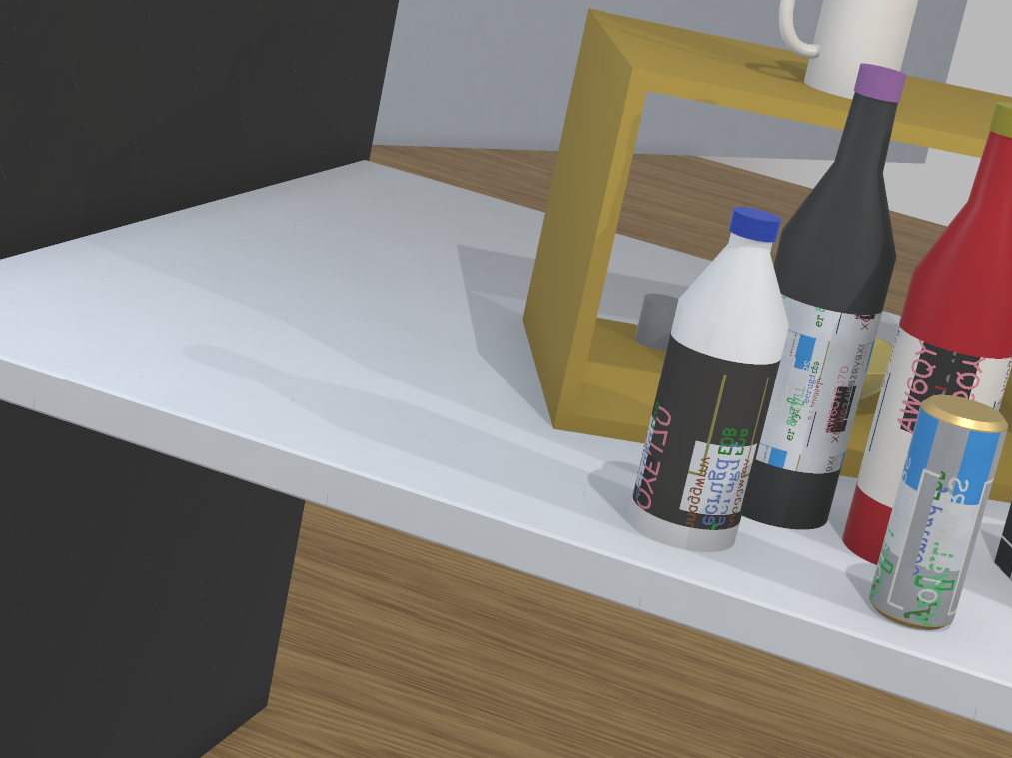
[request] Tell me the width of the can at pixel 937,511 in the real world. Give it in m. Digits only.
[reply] 0.05
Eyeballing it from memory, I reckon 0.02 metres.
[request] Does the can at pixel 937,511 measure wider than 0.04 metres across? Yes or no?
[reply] yes
